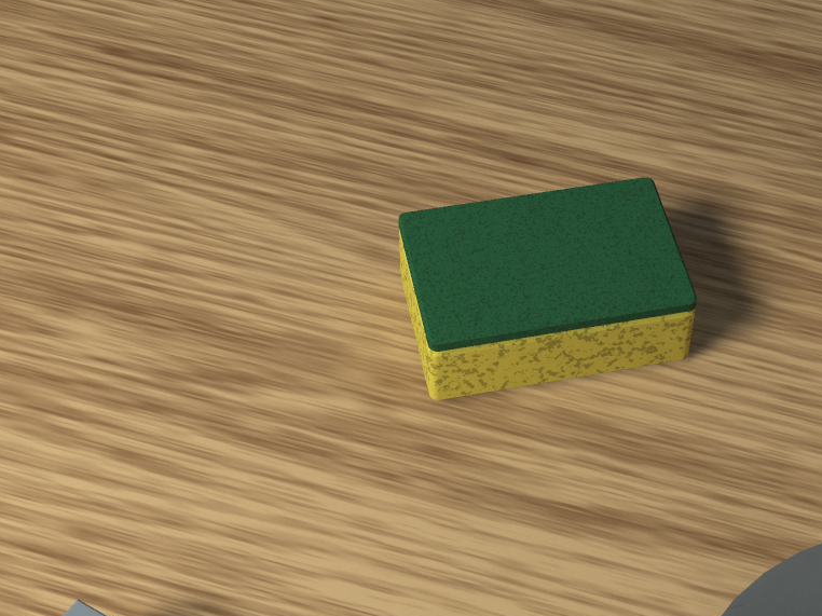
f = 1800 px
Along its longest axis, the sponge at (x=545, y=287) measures 4 inches.
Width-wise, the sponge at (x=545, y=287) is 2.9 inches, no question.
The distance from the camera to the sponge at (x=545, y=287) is 26.3 inches.
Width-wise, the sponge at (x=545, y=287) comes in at 2.9 inches.
